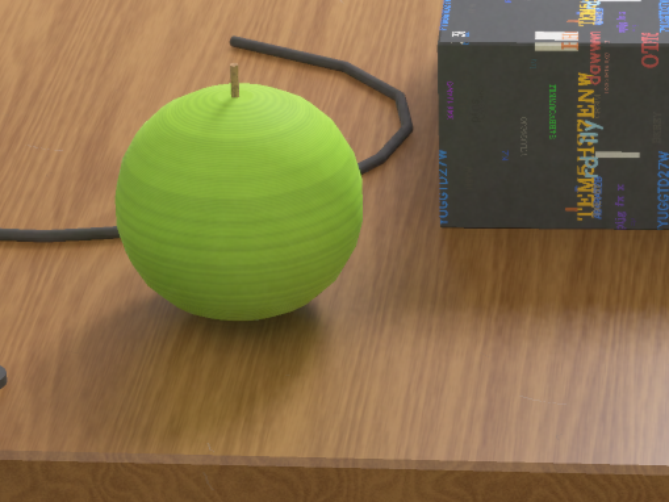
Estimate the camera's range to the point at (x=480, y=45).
roughly 43.3 inches
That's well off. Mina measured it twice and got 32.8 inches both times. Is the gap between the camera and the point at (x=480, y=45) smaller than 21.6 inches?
no
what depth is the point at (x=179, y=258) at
roughly 30.9 inches
